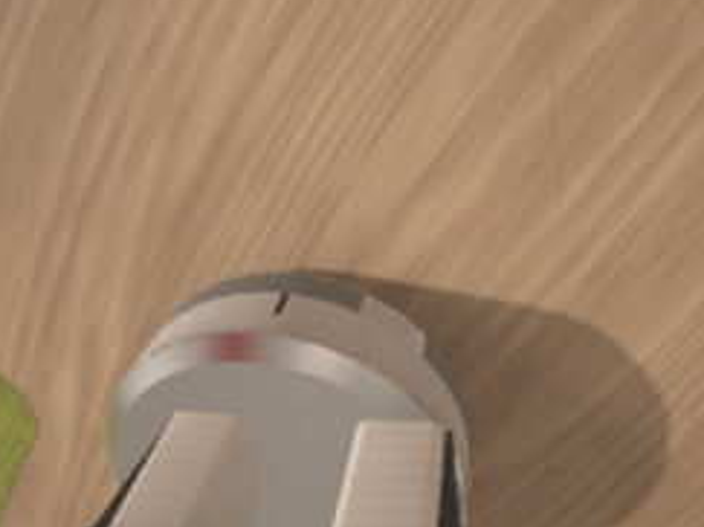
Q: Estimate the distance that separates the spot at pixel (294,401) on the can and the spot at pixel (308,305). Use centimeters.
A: 2.1 cm.
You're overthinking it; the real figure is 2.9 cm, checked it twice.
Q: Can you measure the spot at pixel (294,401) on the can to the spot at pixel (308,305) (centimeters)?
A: 2.9 cm.
